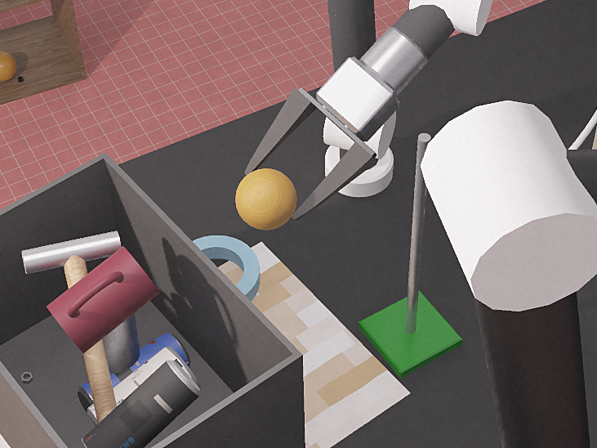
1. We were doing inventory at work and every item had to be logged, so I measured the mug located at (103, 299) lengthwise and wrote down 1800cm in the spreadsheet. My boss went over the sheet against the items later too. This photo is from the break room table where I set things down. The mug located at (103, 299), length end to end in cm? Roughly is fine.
It looks closer to 11cm, so I'd double-check that 1800cm.
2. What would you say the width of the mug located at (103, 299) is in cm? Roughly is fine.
About 7cm.
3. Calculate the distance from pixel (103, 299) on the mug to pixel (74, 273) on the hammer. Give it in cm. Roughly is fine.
Around 6cm, point to point.
